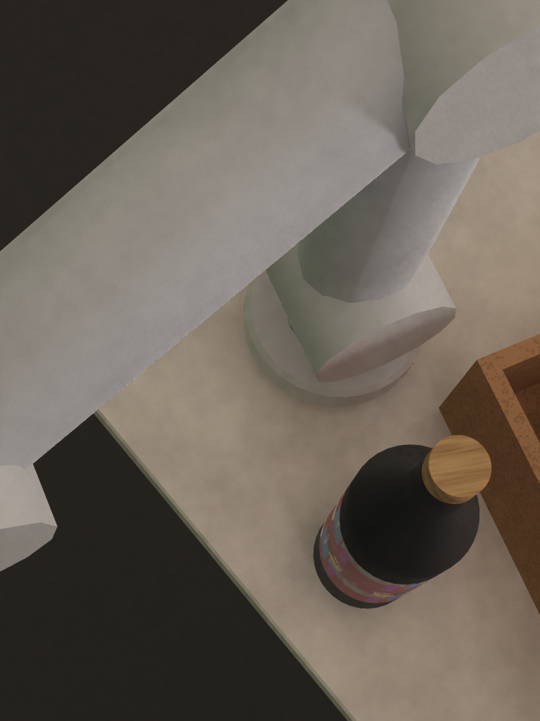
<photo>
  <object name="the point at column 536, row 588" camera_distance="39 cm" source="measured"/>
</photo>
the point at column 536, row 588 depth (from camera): 39 cm
